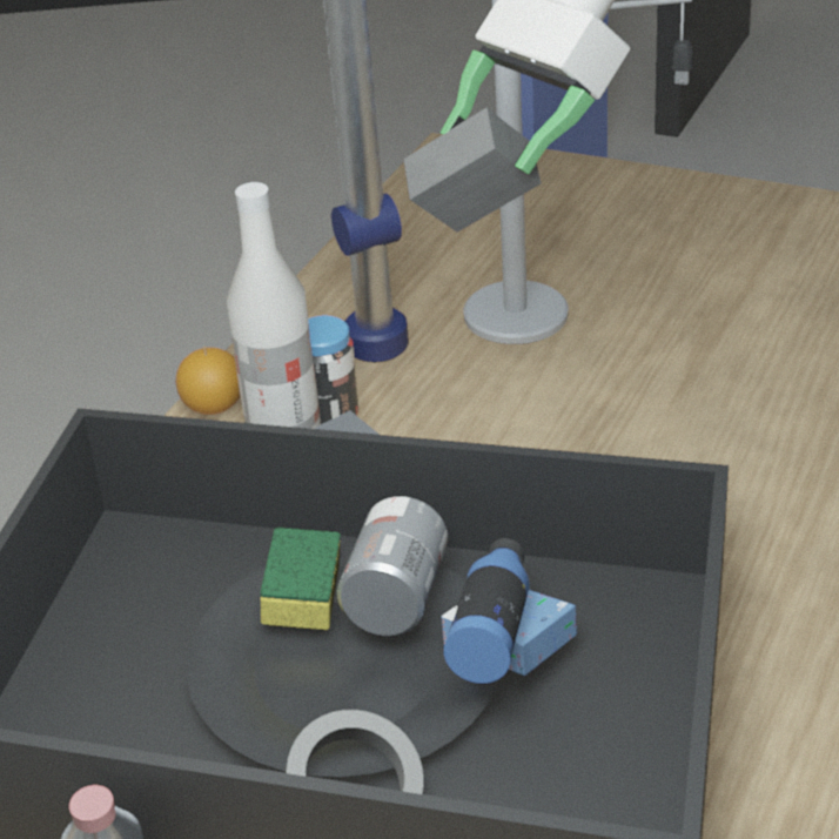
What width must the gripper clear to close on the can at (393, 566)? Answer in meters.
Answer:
about 0.07 m
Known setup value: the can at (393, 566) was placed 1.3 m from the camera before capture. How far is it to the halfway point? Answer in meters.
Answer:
0.65 m
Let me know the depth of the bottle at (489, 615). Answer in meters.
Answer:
about 1.22 m
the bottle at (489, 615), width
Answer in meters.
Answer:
about 0.05 m
